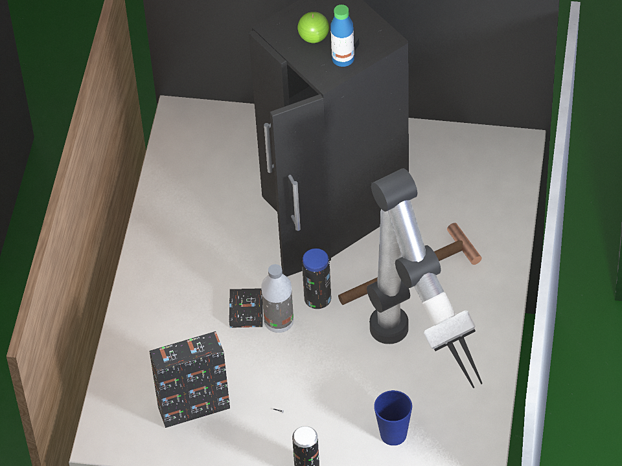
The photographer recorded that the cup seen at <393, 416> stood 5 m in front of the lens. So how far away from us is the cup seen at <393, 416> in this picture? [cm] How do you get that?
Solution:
Distance ≈ 500.0 cm (from the question)
No estimate is needed, so the answer is 500.0 cm.
